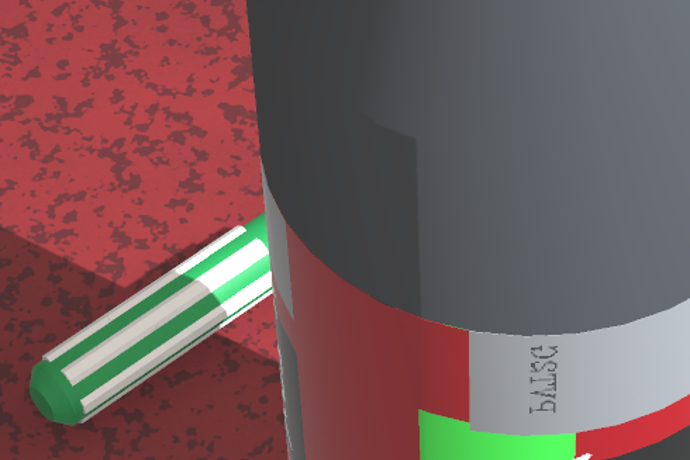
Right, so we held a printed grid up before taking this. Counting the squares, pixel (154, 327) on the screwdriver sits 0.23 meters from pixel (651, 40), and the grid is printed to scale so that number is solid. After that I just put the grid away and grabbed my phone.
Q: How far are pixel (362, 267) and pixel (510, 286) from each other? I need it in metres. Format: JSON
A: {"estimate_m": 0.022}
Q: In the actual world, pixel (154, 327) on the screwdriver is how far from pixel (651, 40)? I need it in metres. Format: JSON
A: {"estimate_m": 0.23}
